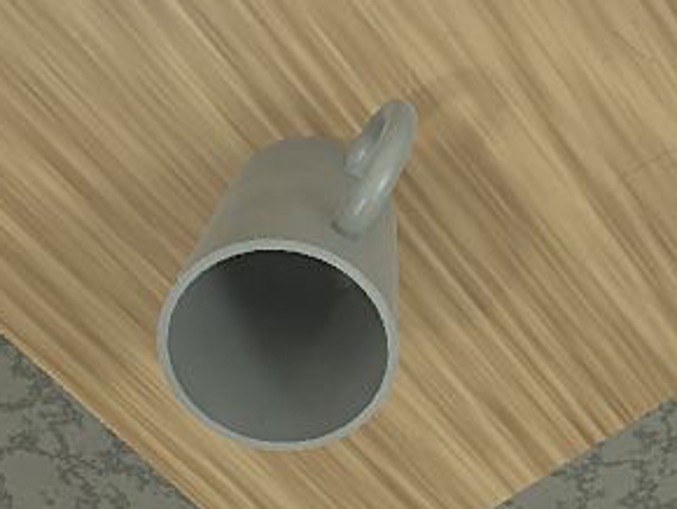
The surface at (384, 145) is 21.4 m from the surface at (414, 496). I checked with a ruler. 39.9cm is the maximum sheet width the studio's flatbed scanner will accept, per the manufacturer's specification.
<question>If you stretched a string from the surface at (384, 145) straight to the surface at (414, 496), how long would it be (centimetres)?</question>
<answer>21.4 m can't be right. It looks like about 21.4cm.</answer>
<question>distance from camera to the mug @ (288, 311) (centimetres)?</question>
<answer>About 33.8cm from the camera.</answer>
